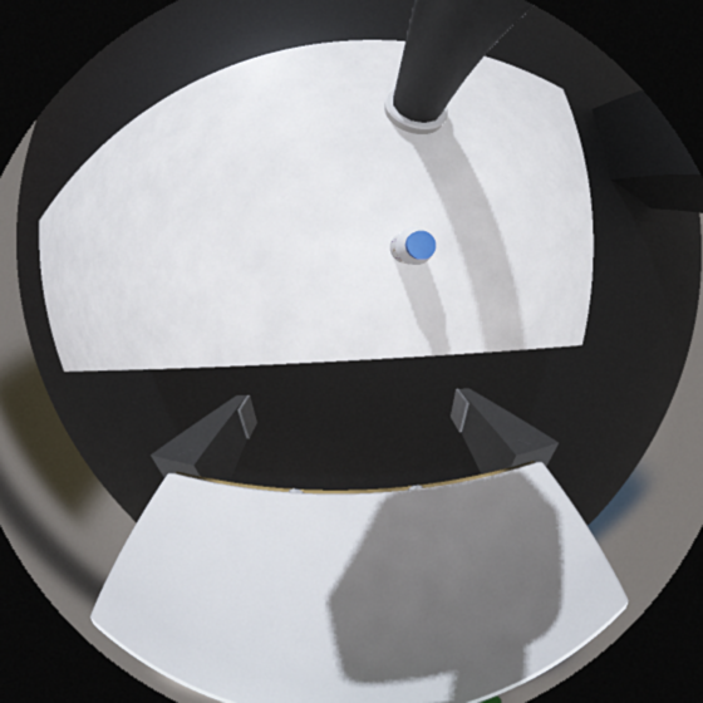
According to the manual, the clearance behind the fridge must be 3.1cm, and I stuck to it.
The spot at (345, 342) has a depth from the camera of 35cm.
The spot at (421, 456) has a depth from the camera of 125cm.
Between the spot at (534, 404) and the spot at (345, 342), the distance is 136cm.
